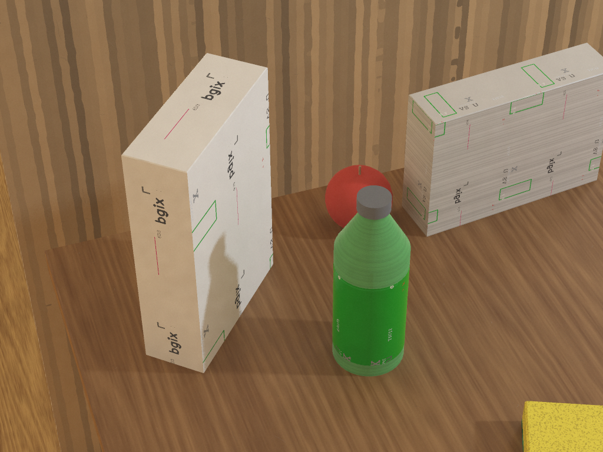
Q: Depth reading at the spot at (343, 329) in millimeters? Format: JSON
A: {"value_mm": 1194}
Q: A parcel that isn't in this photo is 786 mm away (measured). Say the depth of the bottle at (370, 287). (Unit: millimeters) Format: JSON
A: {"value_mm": 1144}
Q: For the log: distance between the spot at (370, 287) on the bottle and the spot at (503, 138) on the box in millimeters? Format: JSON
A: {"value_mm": 268}
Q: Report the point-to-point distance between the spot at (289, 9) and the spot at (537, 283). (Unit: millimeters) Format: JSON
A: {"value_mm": 514}
